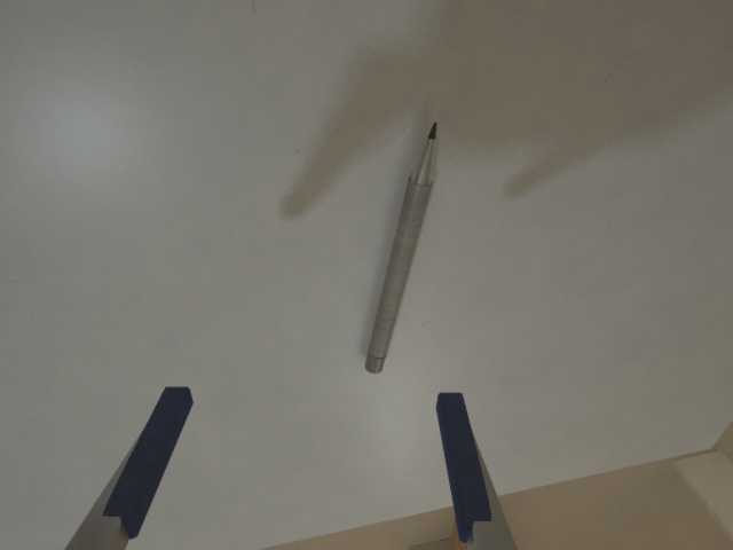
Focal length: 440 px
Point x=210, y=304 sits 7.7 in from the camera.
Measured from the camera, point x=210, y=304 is 7.7 in away.
